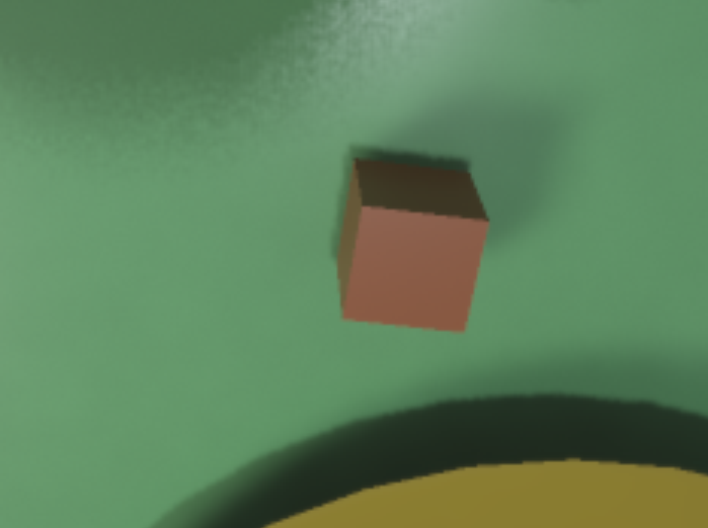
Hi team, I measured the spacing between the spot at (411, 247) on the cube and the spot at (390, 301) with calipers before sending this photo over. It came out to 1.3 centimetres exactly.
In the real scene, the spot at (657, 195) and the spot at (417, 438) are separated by 8.2 centimetres, point to point.
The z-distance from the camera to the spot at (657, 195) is 26.7 centimetres.
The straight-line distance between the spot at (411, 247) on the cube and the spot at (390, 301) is 1.3 centimetres.
